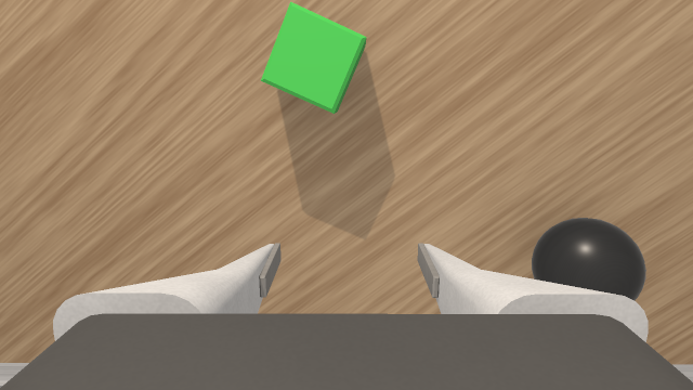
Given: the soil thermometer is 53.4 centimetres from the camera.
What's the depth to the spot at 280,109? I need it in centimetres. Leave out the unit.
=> 17.6
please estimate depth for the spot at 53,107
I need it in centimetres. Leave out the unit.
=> 17.9
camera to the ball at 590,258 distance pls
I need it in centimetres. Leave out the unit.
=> 15
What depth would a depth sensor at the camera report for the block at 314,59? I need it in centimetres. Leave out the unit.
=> 14.4
